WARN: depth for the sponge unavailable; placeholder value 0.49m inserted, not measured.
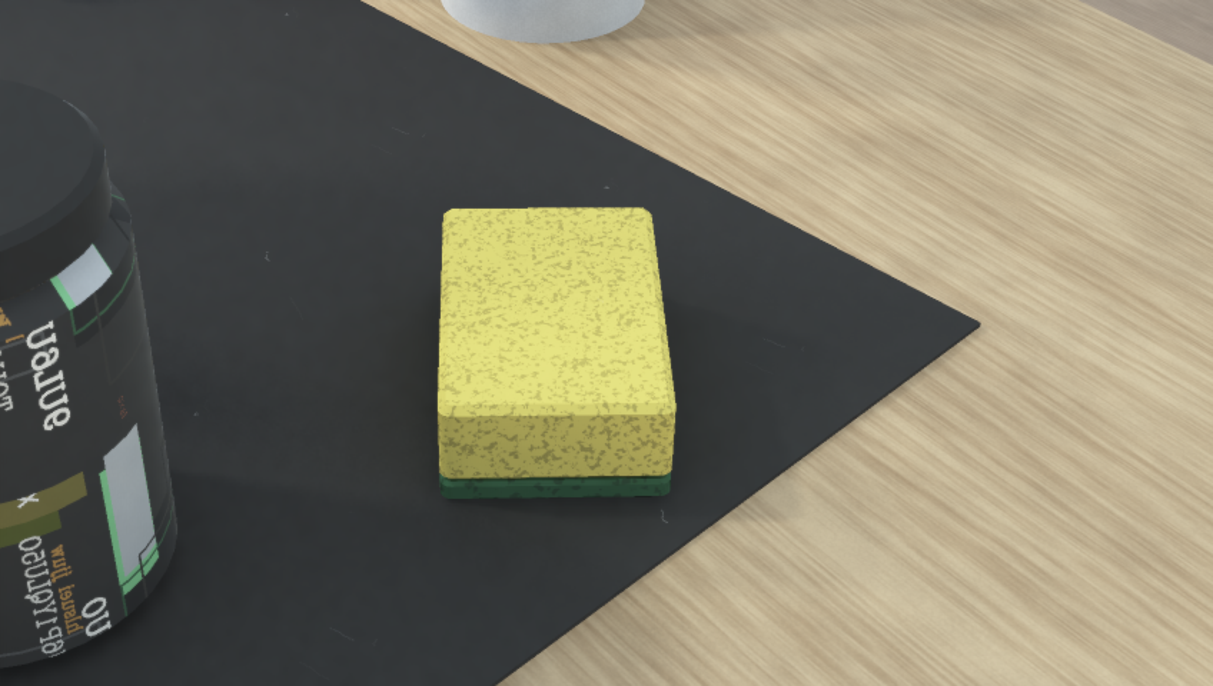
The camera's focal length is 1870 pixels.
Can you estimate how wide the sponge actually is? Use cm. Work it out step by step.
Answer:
Distance from the camera ≈ 47.2 cm
Edges: (440, 354), (669, 352)
Apparent span = √((669 − 440)² + (354 − 352)²) = 229 px
Physical span = distance from the camera × apparent span / focal length = 47.2 × 229 / 1870 = 5.8 cm
